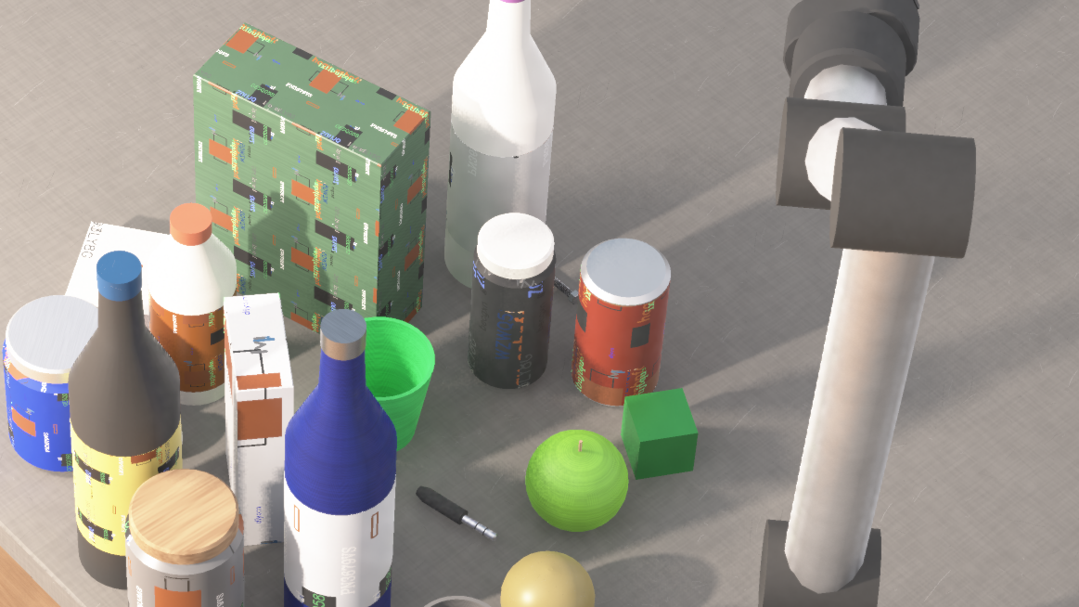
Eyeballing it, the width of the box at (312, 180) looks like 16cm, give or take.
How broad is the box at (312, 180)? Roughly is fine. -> 18cm
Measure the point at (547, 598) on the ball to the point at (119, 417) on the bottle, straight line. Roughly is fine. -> 33cm
